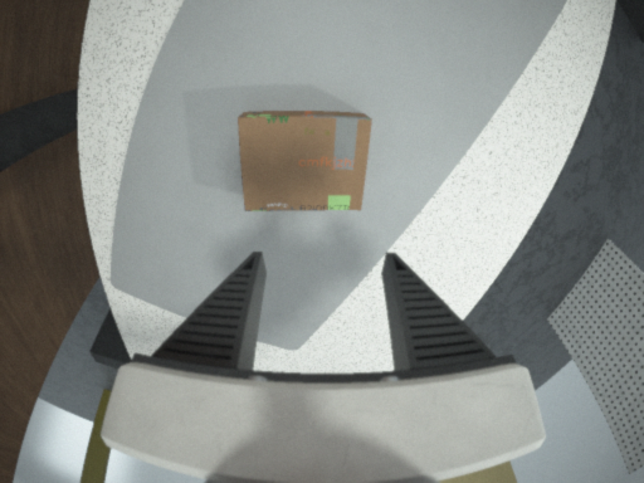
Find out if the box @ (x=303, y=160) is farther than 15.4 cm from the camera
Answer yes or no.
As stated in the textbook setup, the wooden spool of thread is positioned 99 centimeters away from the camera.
Yes

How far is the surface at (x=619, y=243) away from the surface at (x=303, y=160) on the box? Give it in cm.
265.2 cm

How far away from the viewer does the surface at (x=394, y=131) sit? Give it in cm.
21 cm

